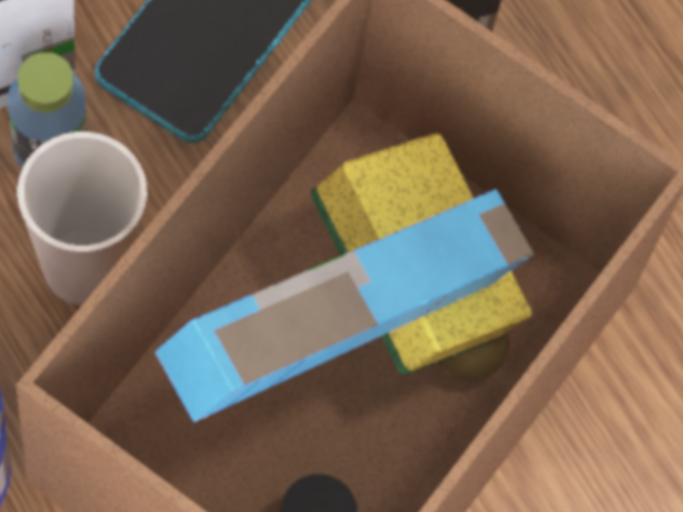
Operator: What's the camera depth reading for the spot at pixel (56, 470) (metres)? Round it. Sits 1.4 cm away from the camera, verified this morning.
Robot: I think there's been a mix-up: it looks like 1.4 m, not 1.4 cm.
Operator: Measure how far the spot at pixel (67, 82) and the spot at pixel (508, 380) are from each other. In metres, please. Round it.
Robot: approximately 0.3 m
